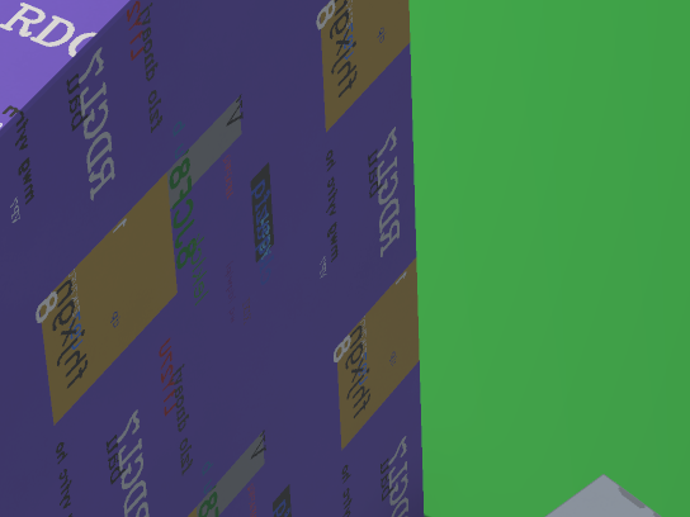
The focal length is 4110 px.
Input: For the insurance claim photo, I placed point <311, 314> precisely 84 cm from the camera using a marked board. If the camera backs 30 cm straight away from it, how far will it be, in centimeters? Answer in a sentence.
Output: Going by the figure you gave, it's 114 cm.
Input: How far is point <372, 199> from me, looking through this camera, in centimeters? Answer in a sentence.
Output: The camera is 84 cm from point <372, 199>.
